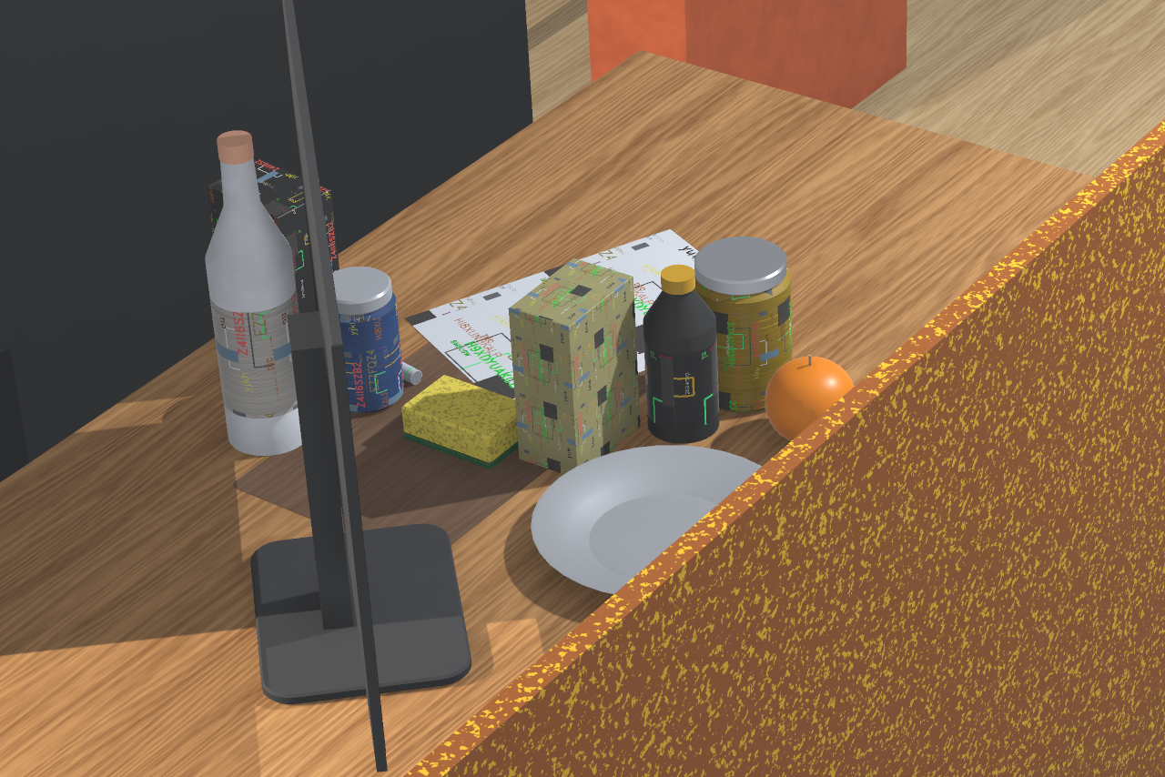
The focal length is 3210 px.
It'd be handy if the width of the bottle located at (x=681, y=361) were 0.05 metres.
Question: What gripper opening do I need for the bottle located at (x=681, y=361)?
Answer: 0.06 metres.

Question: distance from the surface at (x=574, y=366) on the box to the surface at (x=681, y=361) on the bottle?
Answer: 0.11 metres.

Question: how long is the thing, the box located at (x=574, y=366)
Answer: 0.18 metres.

